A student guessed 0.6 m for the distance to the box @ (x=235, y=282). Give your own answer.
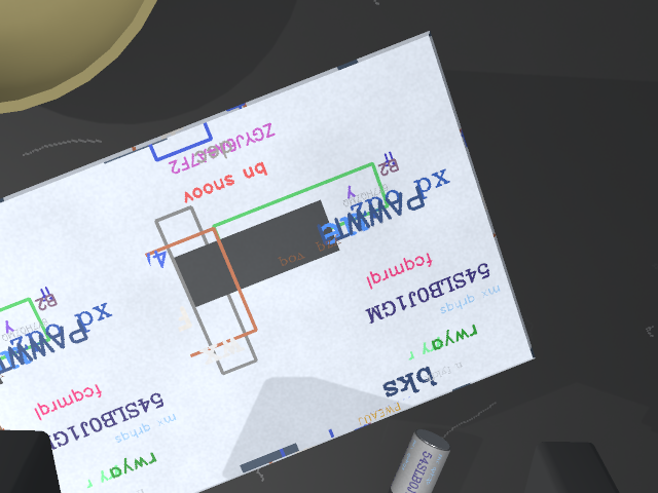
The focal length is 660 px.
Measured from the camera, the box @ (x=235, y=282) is 0.14 m away.
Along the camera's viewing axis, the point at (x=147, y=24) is 0.21 m out.
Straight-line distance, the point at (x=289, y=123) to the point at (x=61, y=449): 0.09 m.
